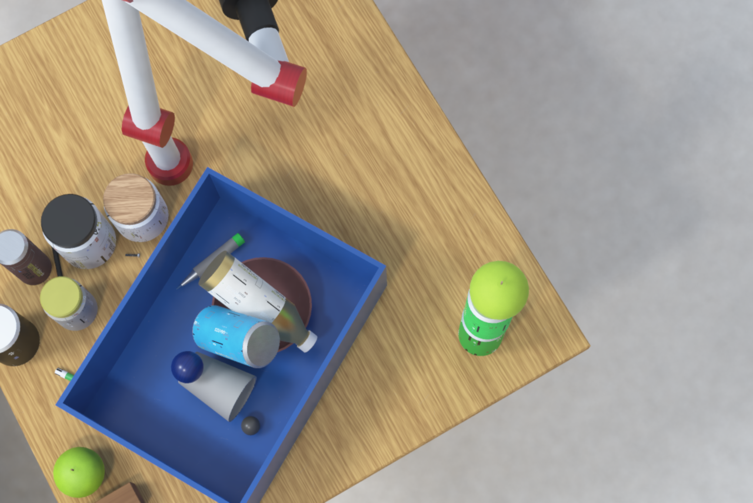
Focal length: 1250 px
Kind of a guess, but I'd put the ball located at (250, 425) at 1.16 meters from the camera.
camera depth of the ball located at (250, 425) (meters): 1.81
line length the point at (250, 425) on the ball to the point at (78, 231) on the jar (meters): 0.37
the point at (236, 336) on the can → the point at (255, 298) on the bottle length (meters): 0.07
